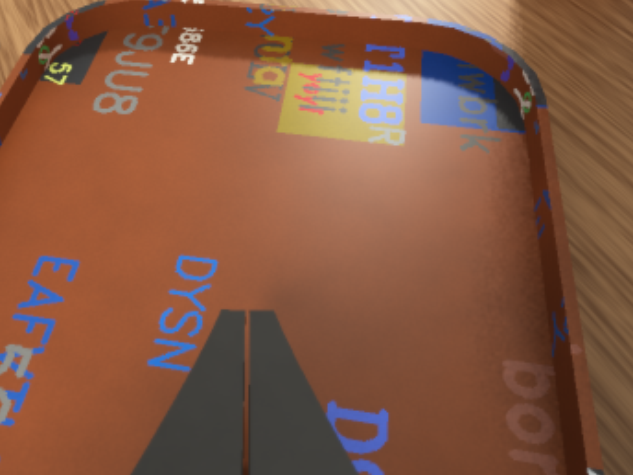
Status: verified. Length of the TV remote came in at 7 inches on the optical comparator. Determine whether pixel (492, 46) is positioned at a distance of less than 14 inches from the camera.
Yes.
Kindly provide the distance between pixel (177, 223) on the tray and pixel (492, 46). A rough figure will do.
4 inches.
